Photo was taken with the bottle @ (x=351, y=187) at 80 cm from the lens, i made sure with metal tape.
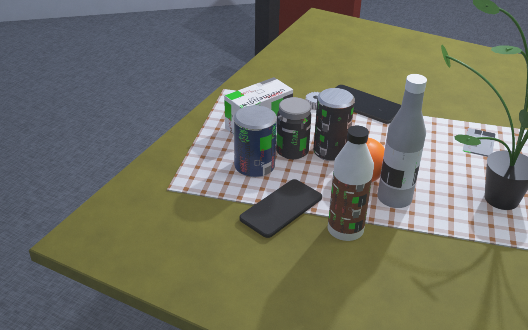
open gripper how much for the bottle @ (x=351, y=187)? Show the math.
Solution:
Distance ≈ 80.0 cm (given)
Opposite edges: (332, 180), (371, 185)
Apparent size = √((371 − 332)² + (185 − 180)²) = 39 px
Focal length ≈ 630 px
True size = distance × apparent size / focal length = 80.0 × 39 / 630 = 5.0 cm
